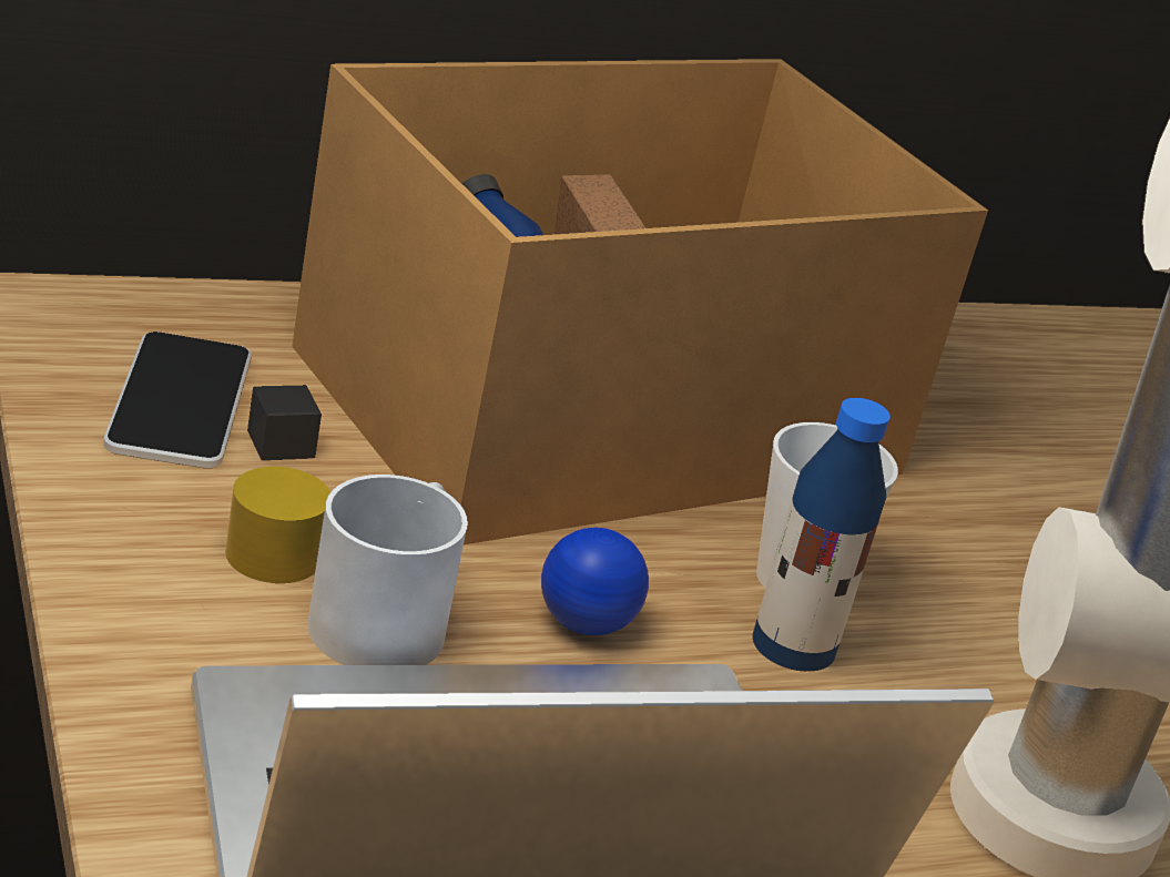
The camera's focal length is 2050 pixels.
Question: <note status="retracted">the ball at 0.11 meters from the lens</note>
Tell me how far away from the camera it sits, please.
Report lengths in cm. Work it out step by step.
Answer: Physical span: about 6.5 cm
Edge pixels: (541, 581), (648, 581)
Span in the image = 648 - 541 = 107 px
Depth = focal length * physical span / span in the image = 2050 * 6.5 / 107 = 124.5 cm
